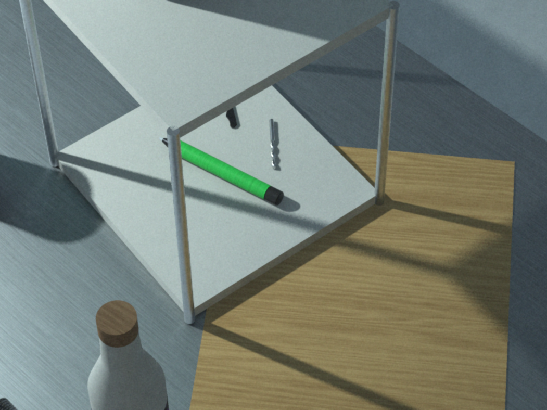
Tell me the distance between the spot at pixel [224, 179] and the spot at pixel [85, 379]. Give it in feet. 0.8 feet
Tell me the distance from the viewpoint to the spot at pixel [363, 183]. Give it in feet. 5 feet
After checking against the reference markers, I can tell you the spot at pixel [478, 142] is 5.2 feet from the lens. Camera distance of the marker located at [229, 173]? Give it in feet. 5 feet
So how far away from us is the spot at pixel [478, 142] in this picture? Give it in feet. 5.2 feet
